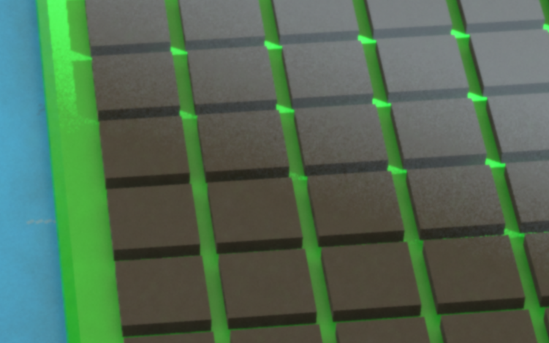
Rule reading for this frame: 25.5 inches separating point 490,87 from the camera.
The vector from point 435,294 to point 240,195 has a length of 2.2 inches.
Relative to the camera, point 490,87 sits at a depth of 25.5 inches.
